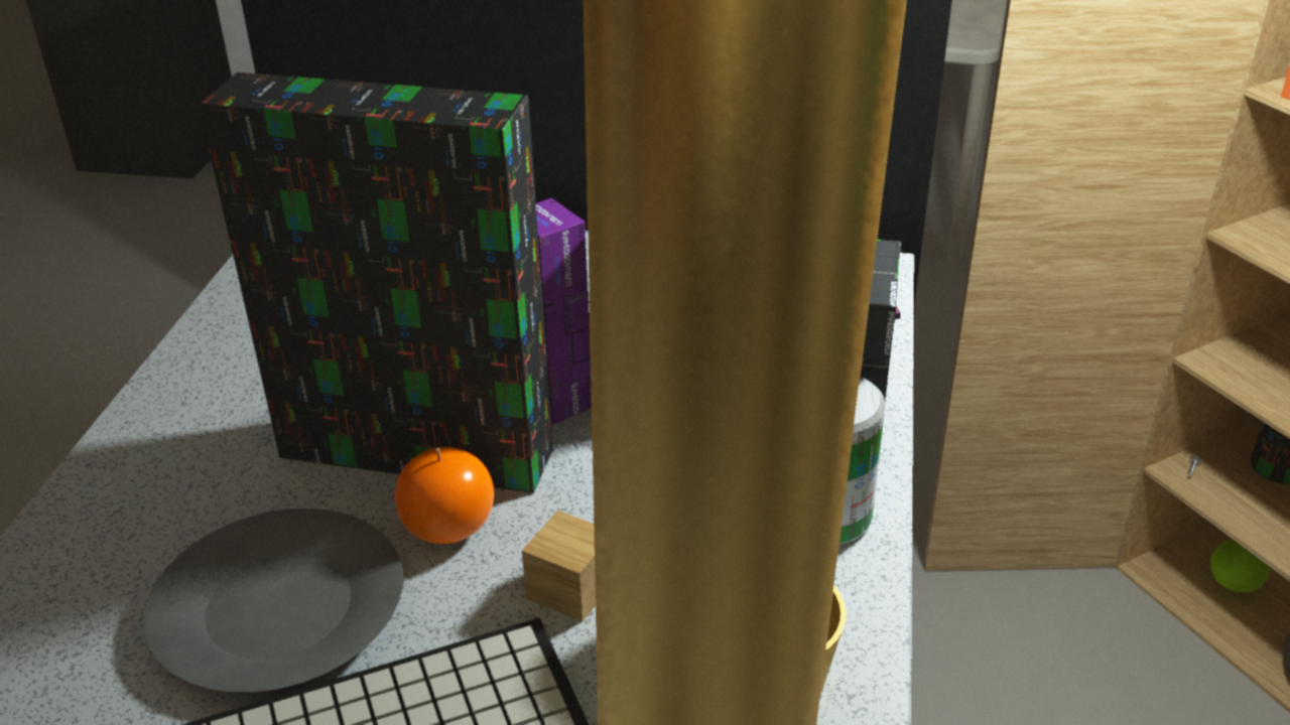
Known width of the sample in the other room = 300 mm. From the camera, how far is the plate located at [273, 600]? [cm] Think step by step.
True size ≈ 17.3 cm
Endpoints: (147, 642), (399, 558)
Size in the image = √((399 - 147)² + (642 - 558)²) = 266 px
Focal length ≈ 1310 px
Depth = focal length × true size / size in the image = 1310 × 17.3 / 266 = 85.2 cm
